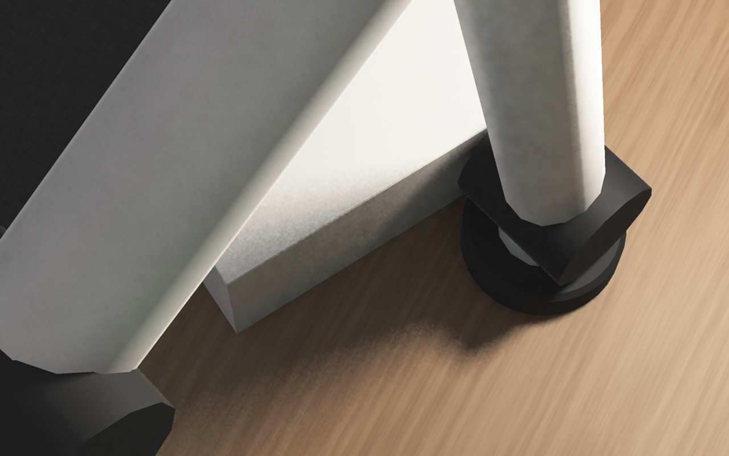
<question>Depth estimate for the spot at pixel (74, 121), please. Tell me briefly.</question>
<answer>Roughly 1950 mm from the viewpoint.</answer>
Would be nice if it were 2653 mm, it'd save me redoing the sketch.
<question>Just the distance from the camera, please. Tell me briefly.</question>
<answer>Its depth is about 1950 mm.</answer>
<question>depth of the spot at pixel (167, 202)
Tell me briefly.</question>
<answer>547 mm, roughly.</answer>
